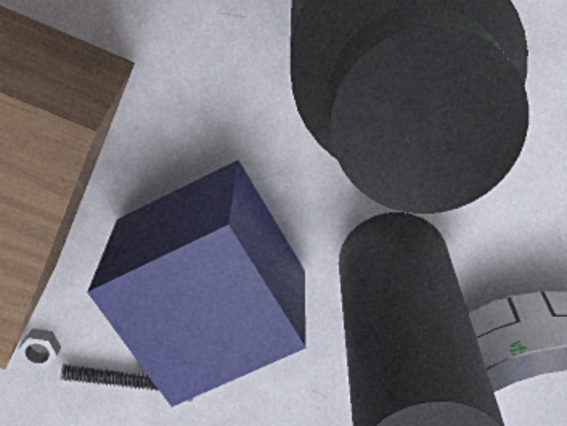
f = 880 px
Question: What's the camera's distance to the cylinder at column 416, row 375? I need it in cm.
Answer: 17.2

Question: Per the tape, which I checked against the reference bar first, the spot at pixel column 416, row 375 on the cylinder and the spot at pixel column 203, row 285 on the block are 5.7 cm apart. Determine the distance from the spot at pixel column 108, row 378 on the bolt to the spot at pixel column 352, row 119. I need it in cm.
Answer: 15.1

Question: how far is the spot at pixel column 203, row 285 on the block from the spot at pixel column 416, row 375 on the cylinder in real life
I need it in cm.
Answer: 5.7

